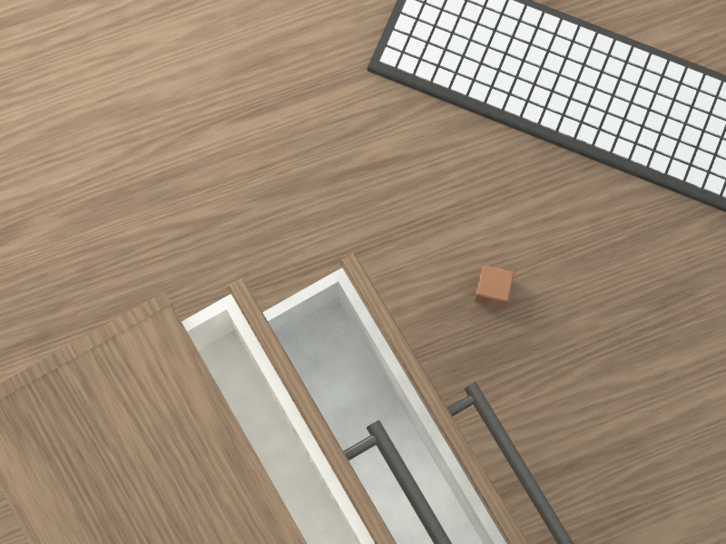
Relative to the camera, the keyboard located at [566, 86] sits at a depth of 154 cm.
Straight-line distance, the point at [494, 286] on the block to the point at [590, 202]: 14 cm.
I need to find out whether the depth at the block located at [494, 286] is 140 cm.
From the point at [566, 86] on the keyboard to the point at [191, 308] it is 43 cm.
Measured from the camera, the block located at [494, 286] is 148 cm away.
